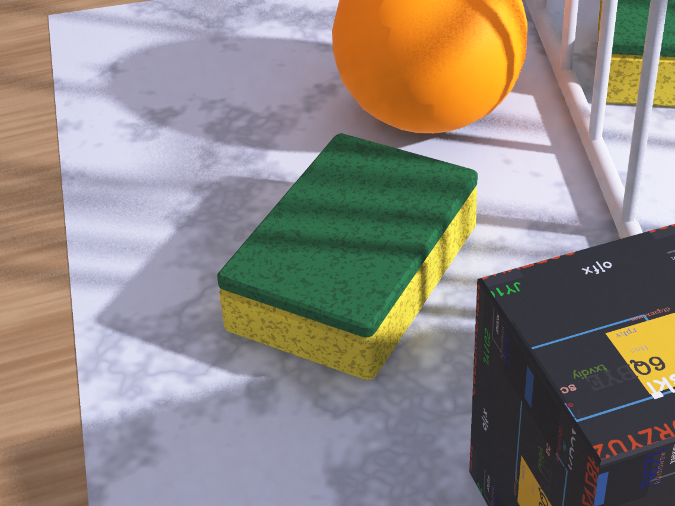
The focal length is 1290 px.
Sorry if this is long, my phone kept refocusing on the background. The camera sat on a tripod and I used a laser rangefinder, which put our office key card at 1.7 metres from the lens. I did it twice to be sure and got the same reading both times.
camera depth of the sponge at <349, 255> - 0.42 metres
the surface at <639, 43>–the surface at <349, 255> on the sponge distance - 0.16 metres
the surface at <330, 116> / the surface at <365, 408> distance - 0.16 metres
